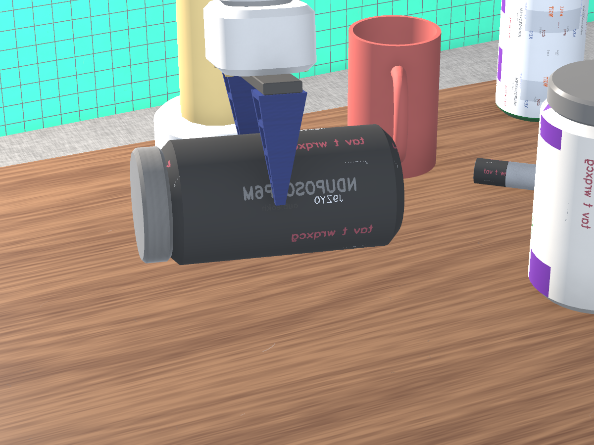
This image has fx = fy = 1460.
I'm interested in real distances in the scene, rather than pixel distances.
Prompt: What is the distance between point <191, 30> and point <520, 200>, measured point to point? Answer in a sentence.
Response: The Euclidean distance from point <191, 30> to point <520, 200> measures 25.7 centimeters.

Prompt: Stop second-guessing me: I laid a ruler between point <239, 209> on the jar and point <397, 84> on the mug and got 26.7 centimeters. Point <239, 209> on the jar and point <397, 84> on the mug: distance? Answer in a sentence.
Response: Measured point to point, point <239, 209> on the jar and point <397, 84> on the mug are 26.7 centimeters apart.

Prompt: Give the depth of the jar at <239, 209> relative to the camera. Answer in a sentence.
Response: Relative to the camera, the jar at <239, 209> sits at a depth of 75.2 centimeters.

